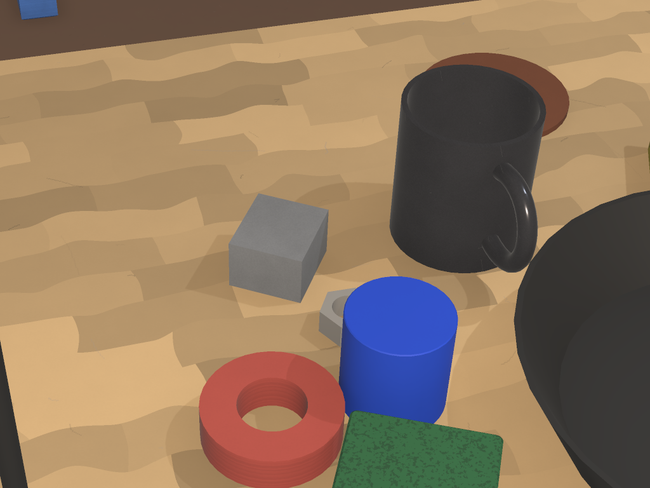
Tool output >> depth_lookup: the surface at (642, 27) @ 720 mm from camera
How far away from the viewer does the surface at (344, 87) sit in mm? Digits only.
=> 661
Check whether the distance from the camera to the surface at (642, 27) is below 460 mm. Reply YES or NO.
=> NO.
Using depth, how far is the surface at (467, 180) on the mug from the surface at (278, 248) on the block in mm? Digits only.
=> 84
